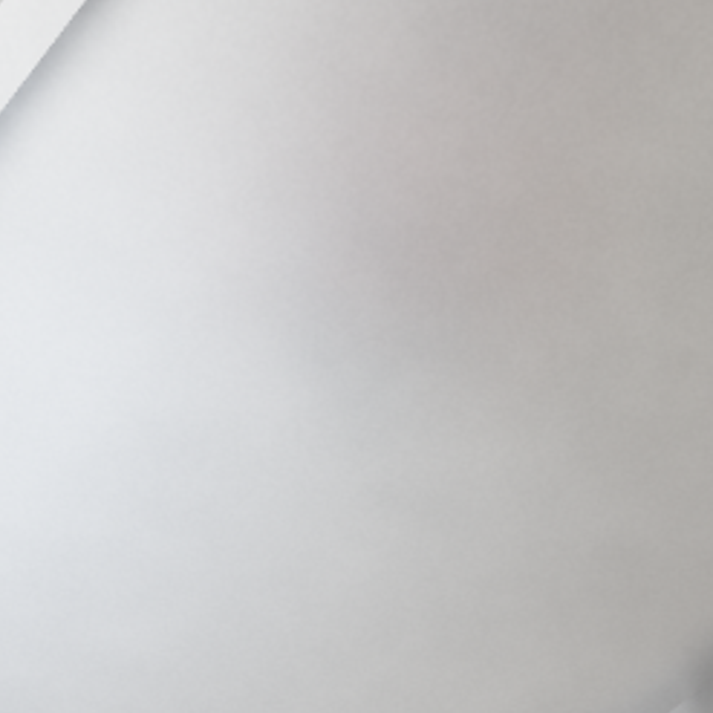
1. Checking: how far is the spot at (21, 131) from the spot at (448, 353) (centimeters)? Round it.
6
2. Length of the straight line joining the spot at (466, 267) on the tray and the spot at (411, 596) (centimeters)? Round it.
5
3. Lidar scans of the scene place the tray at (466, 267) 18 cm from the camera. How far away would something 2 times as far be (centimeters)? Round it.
36
